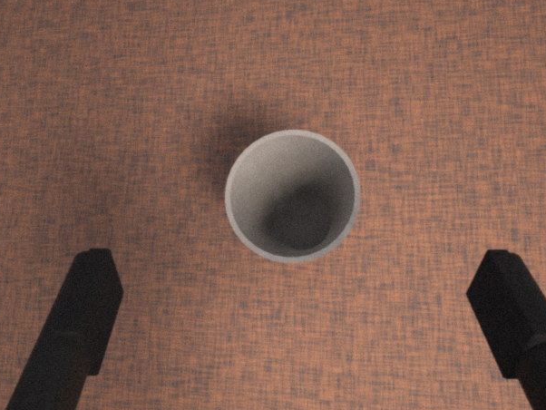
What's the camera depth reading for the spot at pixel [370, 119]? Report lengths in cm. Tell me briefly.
Estimated at 34 cm.
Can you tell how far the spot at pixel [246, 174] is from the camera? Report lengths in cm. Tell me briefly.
About 24.7 cm.
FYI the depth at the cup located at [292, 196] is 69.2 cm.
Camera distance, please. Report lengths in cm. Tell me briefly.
69.2 cm.
